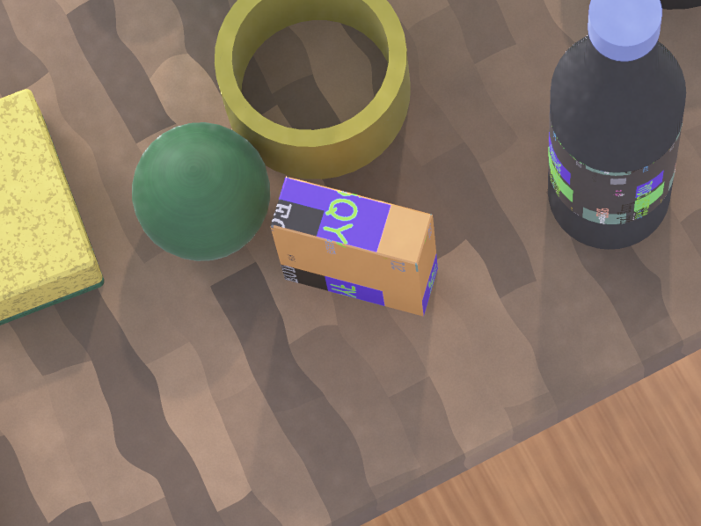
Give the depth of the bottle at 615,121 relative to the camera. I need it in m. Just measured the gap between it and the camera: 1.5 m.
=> 1.5 m
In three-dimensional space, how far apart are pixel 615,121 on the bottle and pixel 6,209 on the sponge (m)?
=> About 0.38 m
